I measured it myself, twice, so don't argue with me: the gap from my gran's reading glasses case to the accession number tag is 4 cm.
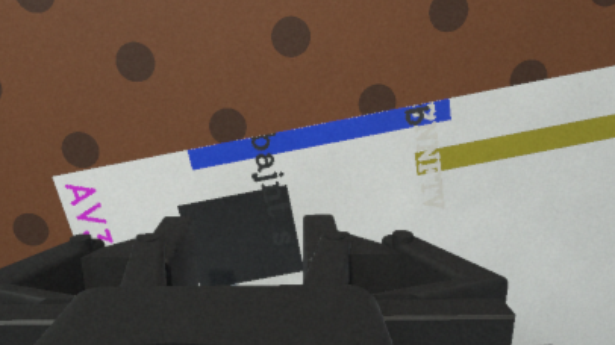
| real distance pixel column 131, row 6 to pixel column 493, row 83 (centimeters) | 11 |
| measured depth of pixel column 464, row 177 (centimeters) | 15 |
